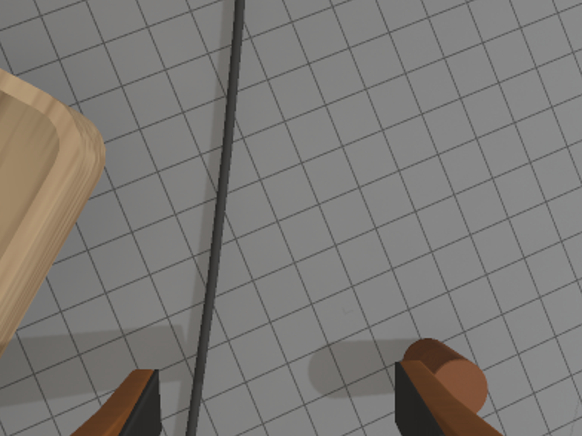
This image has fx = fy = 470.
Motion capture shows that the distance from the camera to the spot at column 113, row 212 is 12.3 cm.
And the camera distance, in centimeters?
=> 12.3 cm from the camera.
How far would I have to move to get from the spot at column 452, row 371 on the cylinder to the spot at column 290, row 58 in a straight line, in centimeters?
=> I get 9 cm.
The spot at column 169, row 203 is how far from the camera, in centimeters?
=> Depth: 12.5 cm.
